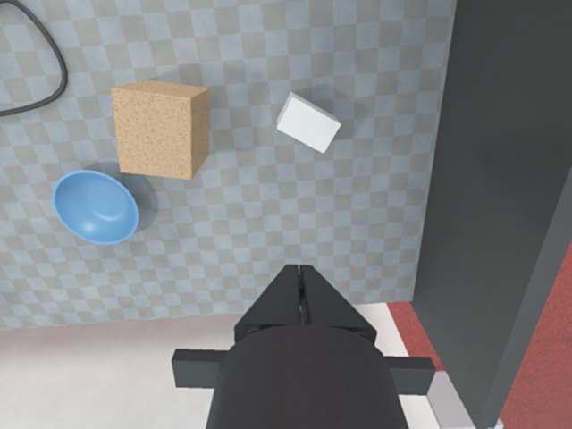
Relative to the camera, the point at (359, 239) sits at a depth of 44.2 centimetres.
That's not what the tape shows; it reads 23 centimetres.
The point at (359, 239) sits 23 centimetres from the camera.
